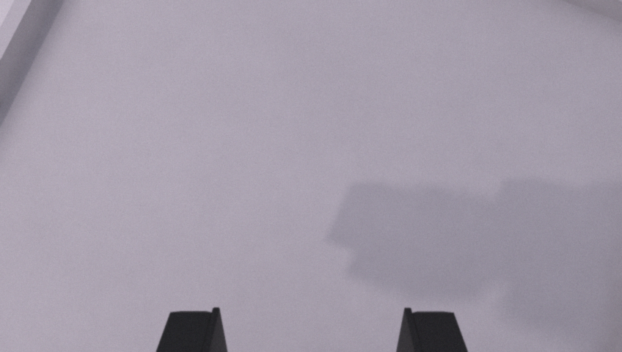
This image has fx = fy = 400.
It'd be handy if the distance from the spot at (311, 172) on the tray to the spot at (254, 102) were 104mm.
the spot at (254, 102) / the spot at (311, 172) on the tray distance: 39mm
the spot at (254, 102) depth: 170mm
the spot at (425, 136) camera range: 171mm
